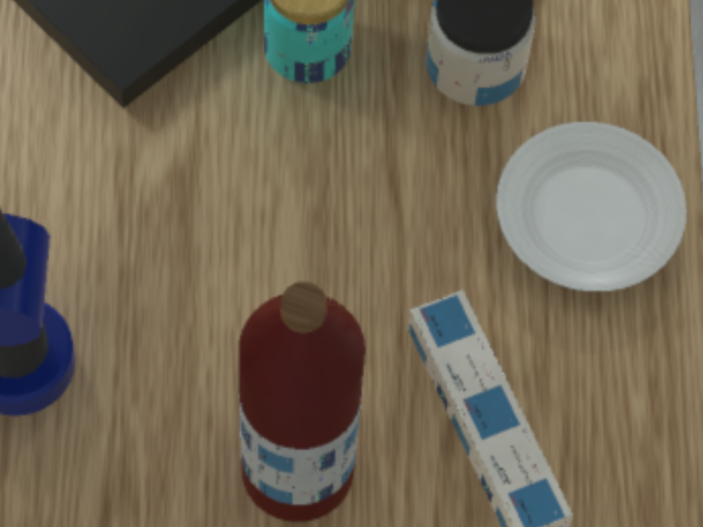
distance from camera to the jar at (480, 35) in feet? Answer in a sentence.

The distance from the camera to the jar at (480, 35) is 6.3ft.

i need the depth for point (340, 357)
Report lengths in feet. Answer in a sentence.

Point (340, 357) is at a depth of 5.3ft.

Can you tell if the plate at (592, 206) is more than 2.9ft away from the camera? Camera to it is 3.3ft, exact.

yes

